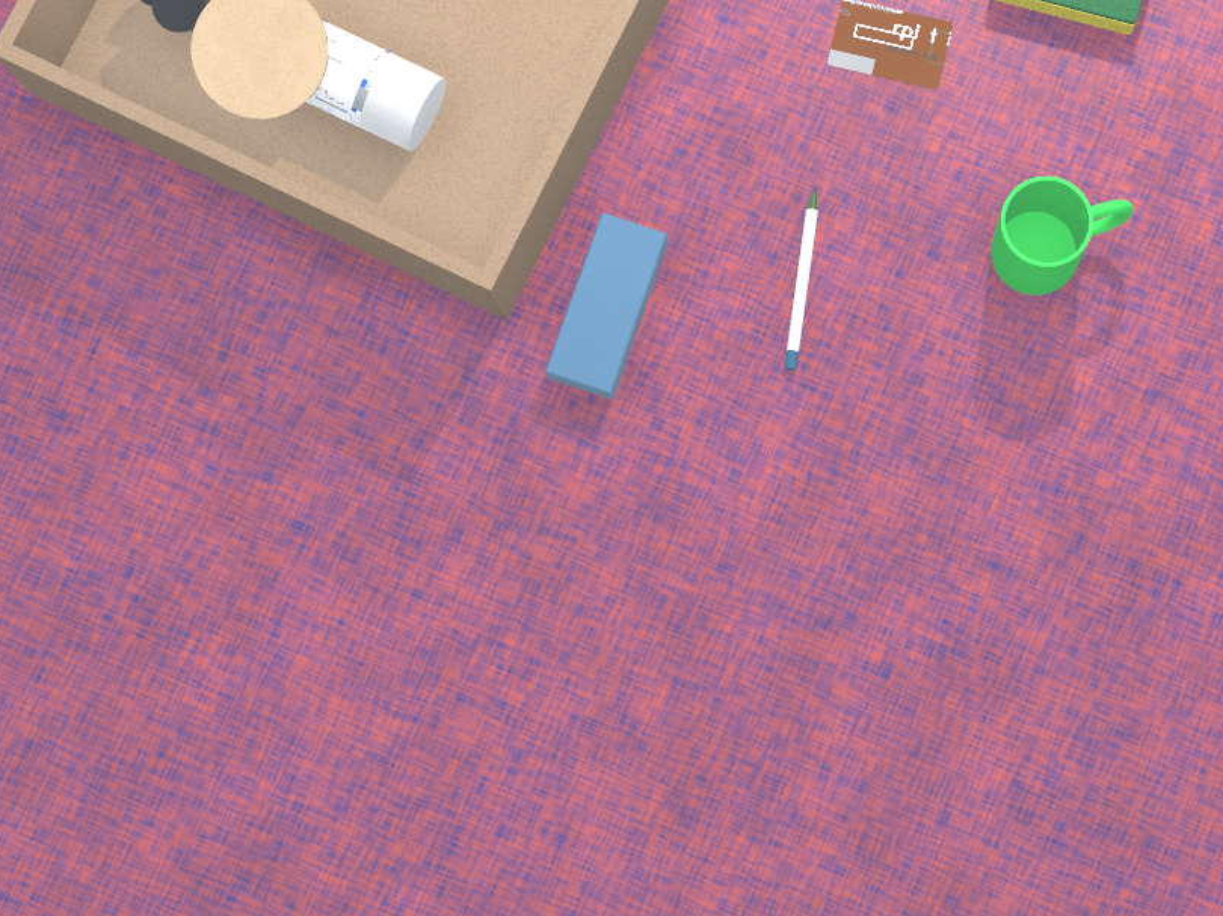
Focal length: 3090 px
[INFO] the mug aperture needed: 0.09 metres.
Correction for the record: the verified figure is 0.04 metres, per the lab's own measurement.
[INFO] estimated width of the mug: 0.04 metres.
